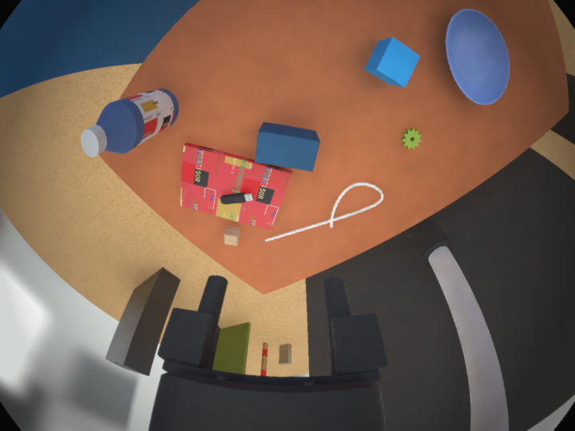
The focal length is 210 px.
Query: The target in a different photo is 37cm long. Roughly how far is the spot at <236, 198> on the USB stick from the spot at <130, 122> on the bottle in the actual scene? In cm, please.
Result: 19.5cm
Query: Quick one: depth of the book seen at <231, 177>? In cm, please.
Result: 31.5cm
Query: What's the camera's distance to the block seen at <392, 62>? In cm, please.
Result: 17.7cm
